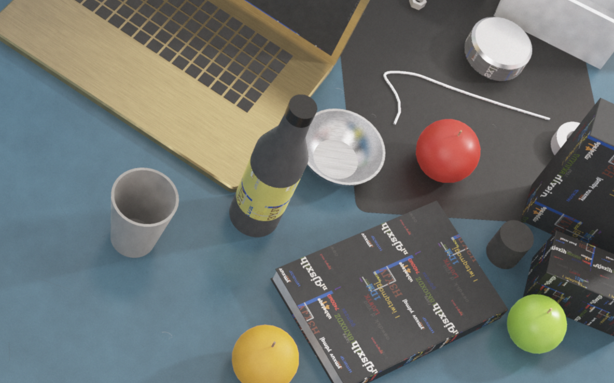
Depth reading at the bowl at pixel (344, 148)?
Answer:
1.61 m
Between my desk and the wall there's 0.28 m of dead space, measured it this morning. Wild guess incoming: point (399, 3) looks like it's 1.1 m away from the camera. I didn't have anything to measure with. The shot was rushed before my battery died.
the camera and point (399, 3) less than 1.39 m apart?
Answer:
No
